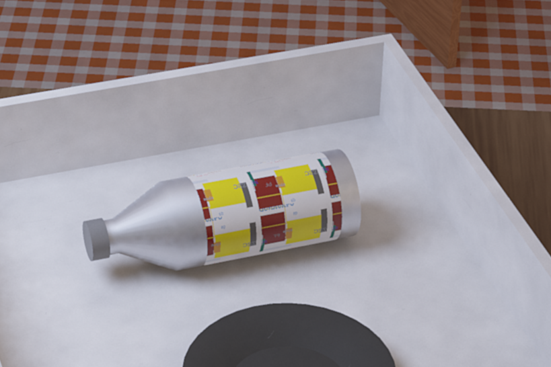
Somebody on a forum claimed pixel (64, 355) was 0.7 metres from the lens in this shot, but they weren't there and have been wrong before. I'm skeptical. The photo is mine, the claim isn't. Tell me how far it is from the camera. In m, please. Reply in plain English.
The depth is 1.4 metres.
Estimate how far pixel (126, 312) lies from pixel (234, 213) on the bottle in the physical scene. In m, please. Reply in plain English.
It comes to 0.1 metres.
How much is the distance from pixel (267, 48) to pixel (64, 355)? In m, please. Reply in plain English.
The distance is about 1.5 metres.
